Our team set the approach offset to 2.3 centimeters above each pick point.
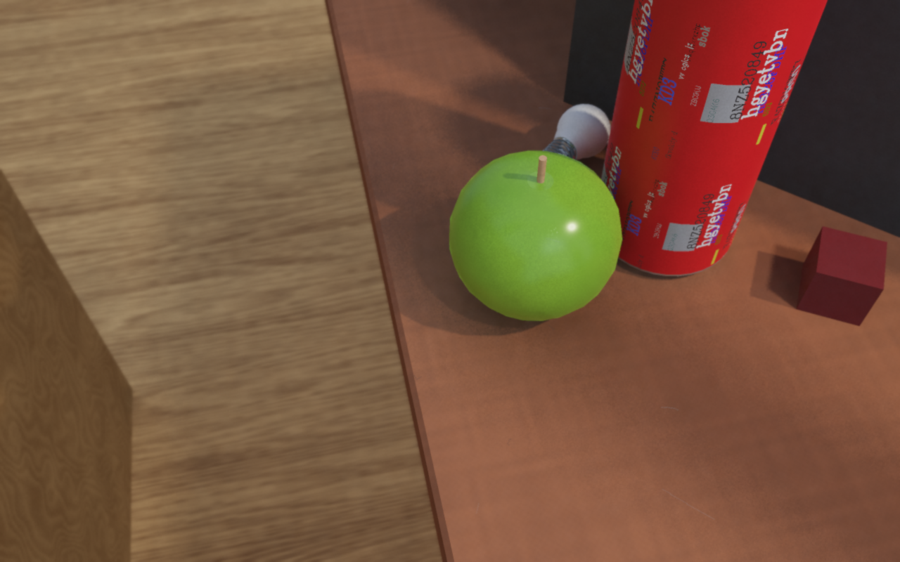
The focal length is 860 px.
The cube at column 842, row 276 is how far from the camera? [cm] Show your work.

Physical span ≈ 2.9 cm
Edges: (802, 266), (883, 286)
Apparent span = sqrt((883 - 802)^2 + (286 - 266)^2) = 83 px
Distance = focal length * physical span / apparent span = 860 * 2.9 / 83 = 30.0 cm
